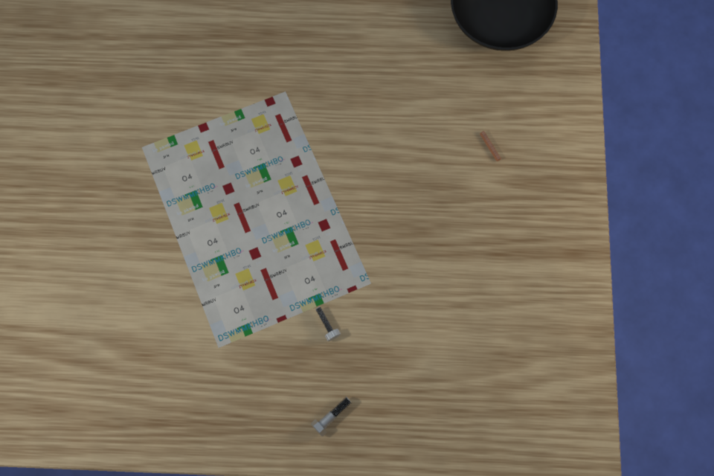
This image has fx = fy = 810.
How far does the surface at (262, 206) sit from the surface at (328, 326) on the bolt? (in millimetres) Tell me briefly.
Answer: Just about 187 millimeters.
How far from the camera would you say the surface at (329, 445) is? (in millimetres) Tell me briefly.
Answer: The surface at (329, 445) sits about 983 millimeters away.
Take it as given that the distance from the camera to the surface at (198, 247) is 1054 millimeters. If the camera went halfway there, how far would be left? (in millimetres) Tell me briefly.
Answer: It works out to 527 millimeters.
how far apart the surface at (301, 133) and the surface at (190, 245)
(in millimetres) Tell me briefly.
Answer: I get 212 millimeters.
